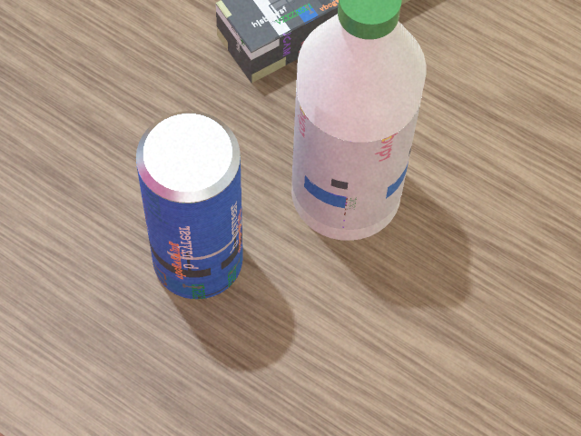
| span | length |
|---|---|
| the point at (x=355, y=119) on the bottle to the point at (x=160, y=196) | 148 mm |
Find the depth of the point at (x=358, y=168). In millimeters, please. It's 1043 mm away.
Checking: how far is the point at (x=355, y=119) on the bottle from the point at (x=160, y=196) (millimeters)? 148 mm, going by the figure you gave.
